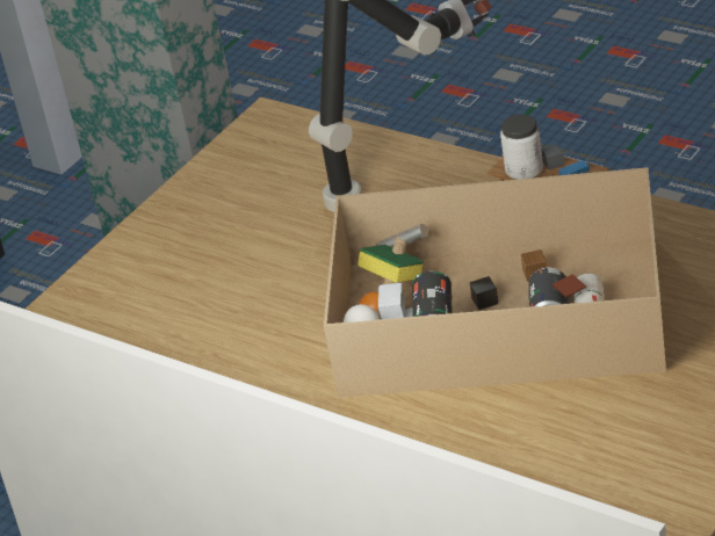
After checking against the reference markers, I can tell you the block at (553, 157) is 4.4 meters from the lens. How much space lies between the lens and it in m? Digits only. 4.4
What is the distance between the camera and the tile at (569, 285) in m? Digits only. 4.15
